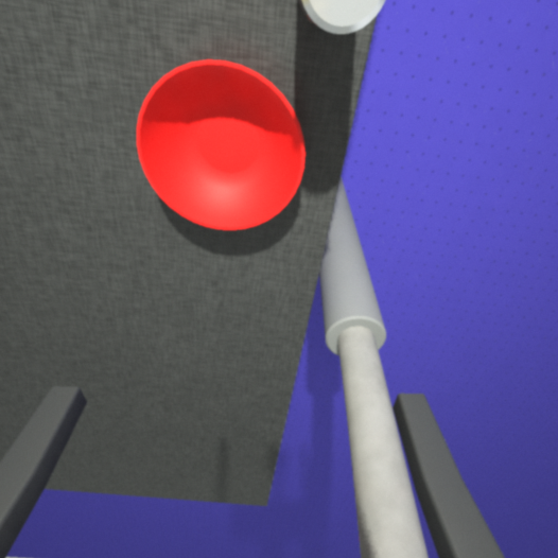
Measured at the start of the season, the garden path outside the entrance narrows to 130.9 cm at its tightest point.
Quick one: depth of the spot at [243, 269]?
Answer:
48.9 cm
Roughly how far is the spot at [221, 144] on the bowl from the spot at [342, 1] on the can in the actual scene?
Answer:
20.5 cm
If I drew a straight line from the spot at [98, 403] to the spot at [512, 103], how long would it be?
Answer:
122.3 cm
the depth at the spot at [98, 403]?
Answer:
68.7 cm
